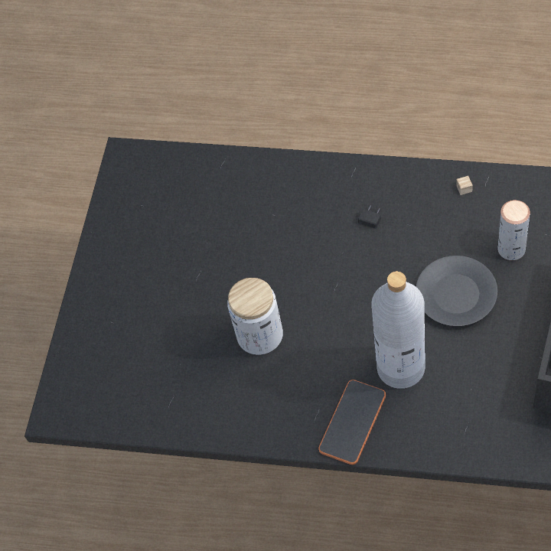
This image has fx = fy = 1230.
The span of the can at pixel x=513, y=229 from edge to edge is 0.05 m.
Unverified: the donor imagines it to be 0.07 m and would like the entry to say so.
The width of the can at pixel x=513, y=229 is 0.05 m.
